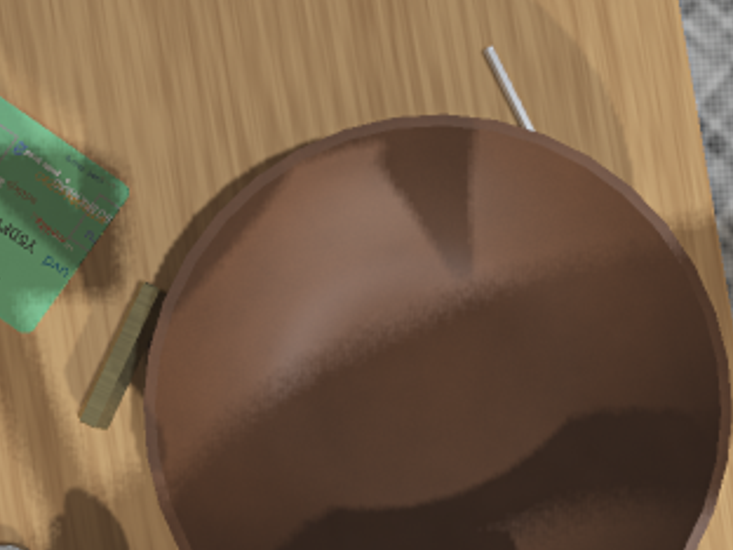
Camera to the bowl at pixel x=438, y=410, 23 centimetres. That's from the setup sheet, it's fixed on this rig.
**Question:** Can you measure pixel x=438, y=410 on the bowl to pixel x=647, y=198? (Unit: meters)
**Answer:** 0.093

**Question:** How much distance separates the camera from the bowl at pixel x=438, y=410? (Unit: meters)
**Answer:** 0.23

